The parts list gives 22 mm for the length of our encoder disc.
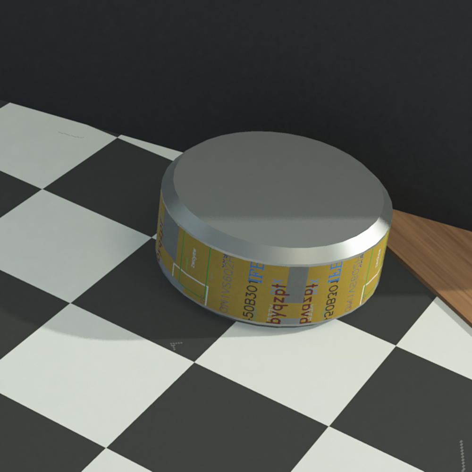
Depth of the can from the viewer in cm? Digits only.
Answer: 47.2
